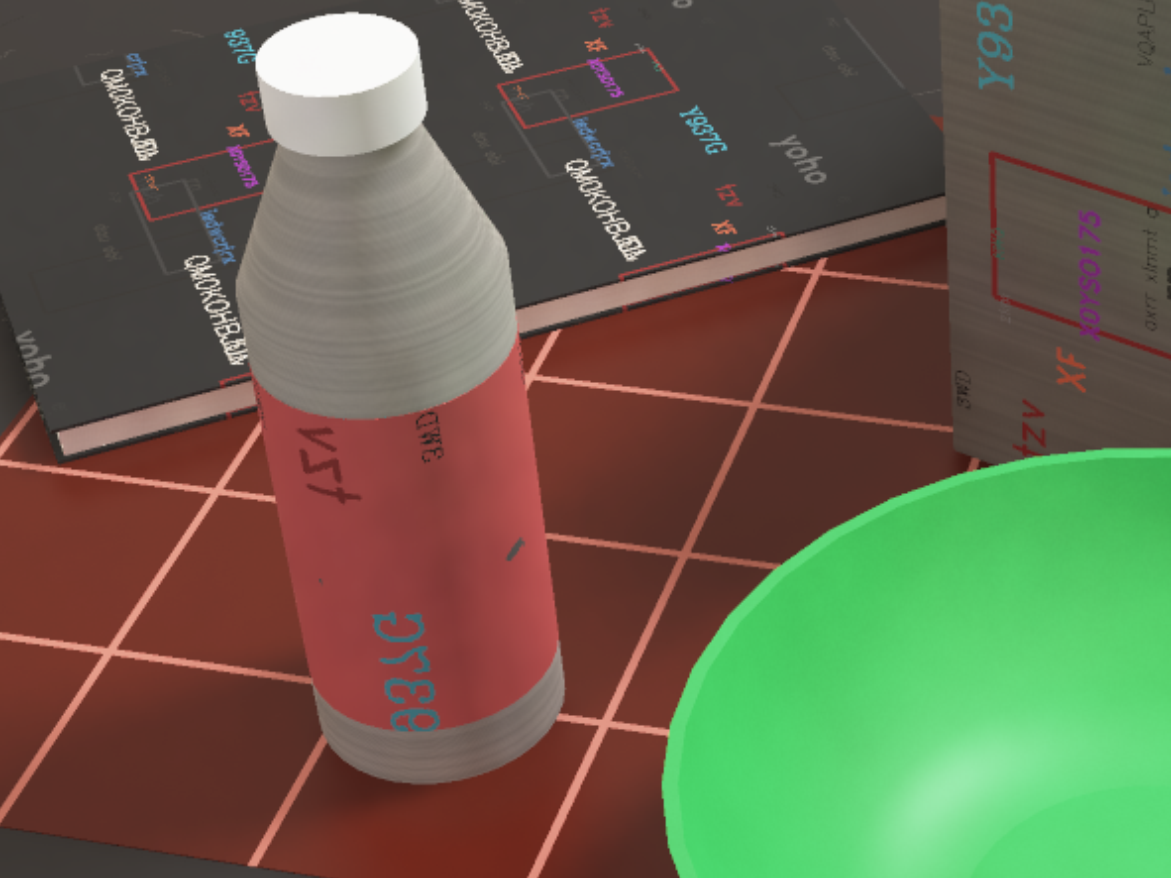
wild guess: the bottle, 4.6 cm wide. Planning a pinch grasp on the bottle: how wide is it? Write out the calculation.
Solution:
Depth ≈ 61.9 cm
Opposite edges: (261, 416), (524, 379)
Apparent span = √((524 − 261)² + (416 − 379)²) = 266 px
Focal length ≈ 3160 px
Real span = depth × apparent span / focal length = 61.9 × 266 / 3160 = 5.2 cm
